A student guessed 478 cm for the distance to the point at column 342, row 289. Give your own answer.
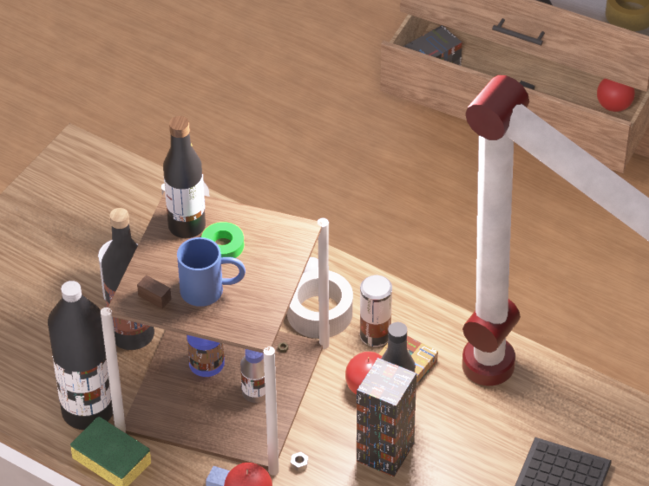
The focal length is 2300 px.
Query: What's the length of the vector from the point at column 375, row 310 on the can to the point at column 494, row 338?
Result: Around 21 cm.
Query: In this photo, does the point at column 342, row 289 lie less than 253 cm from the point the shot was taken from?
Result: No.
